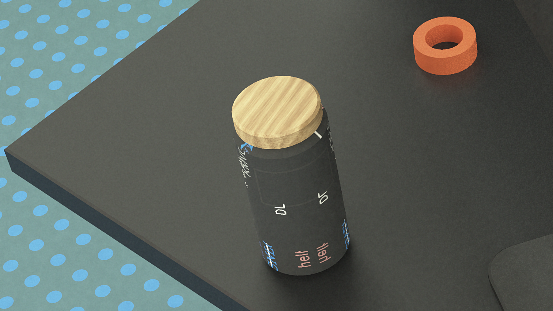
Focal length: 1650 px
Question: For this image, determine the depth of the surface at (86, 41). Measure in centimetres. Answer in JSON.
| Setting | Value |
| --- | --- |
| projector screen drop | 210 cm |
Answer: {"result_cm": 296.7}

